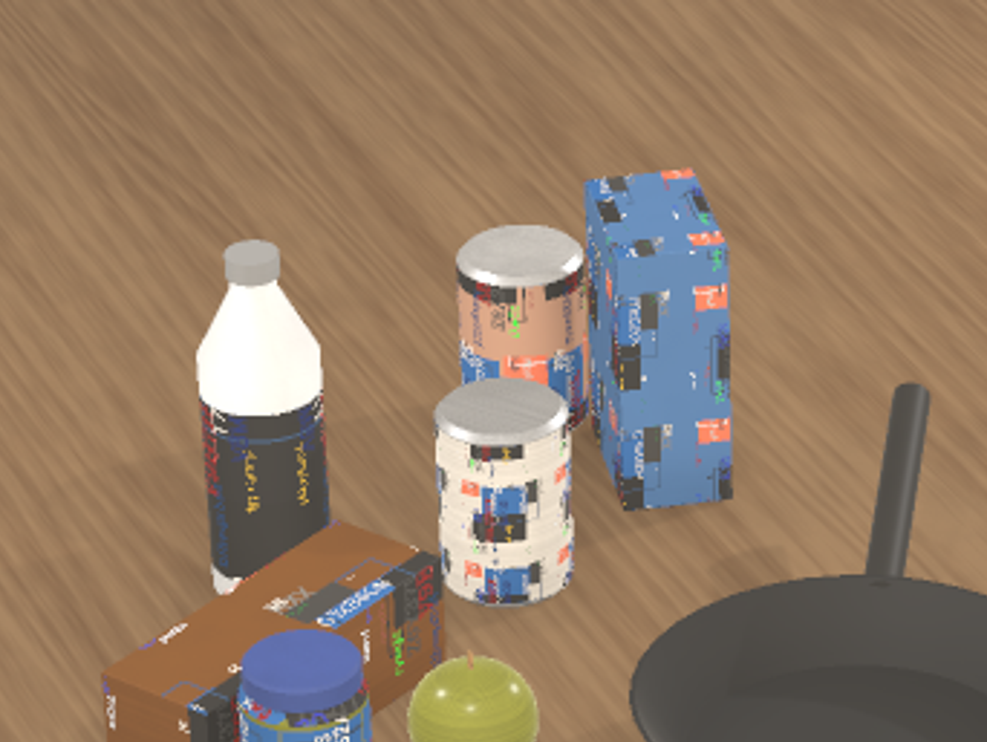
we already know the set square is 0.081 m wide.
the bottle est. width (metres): 0.06
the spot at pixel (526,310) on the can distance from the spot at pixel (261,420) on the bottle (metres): 0.23
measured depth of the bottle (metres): 3.01
